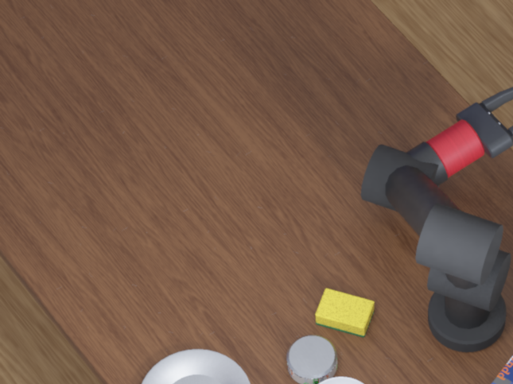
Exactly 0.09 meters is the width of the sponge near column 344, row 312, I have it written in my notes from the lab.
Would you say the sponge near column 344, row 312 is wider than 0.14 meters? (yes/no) no
